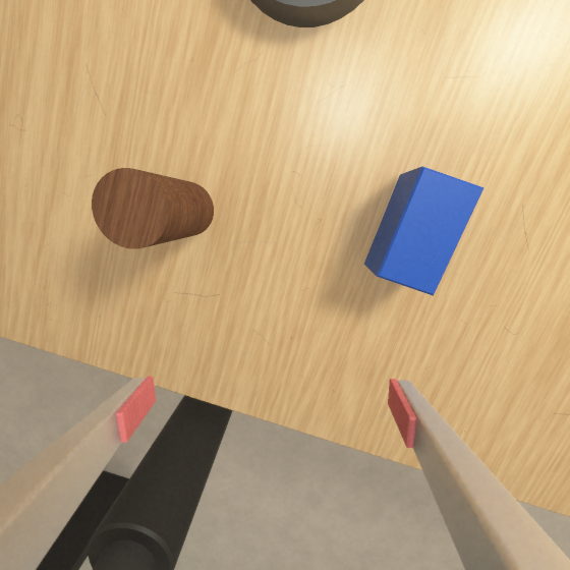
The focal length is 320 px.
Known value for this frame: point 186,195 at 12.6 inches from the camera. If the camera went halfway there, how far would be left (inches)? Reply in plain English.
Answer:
That comes to 6.3 inches.
